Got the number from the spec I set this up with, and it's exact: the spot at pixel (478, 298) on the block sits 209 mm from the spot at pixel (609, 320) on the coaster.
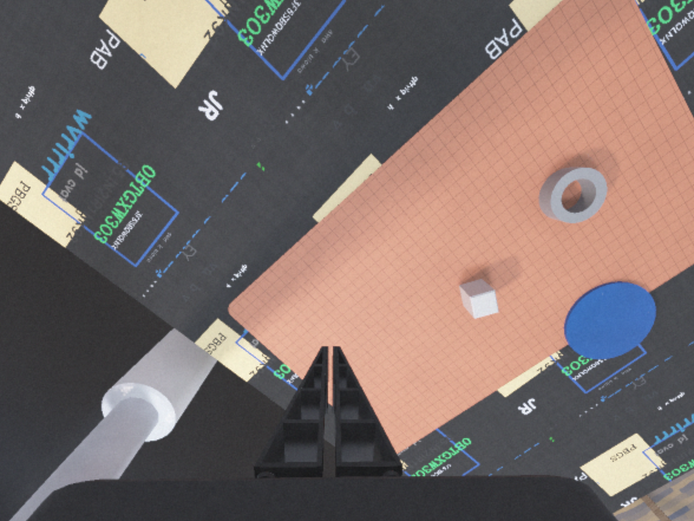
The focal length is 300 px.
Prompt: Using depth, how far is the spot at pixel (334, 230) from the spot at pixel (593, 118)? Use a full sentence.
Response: Taking depth into account, the spot at pixel (334, 230) and the spot at pixel (593, 118) are 320 mm apart.

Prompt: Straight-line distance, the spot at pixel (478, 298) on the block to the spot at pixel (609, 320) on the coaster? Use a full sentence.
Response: The spot at pixel (478, 298) on the block and the spot at pixel (609, 320) on the coaster are 209 mm apart.

